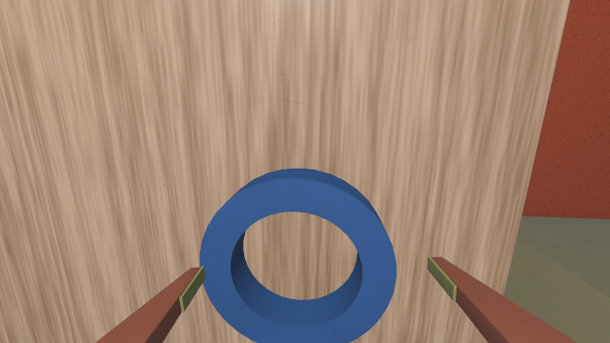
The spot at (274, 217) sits 0.17 m from the camera.
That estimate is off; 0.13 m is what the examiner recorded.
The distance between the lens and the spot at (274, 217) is 0.13 m.
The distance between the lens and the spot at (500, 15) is 0.1 m.
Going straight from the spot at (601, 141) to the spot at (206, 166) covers 1.06 m.
